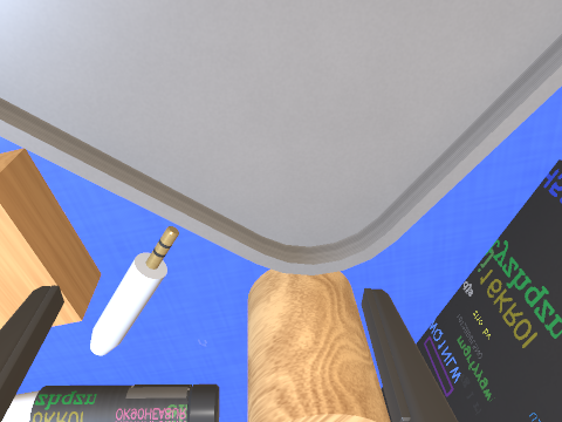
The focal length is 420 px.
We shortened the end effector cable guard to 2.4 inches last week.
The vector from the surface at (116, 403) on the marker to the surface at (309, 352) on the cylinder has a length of 3.1 inches.
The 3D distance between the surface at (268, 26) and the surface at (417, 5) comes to 1.1 inches.
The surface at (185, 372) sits 5.8 inches from the camera.
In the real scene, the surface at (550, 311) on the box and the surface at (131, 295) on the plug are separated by 4.1 inches, point to point.
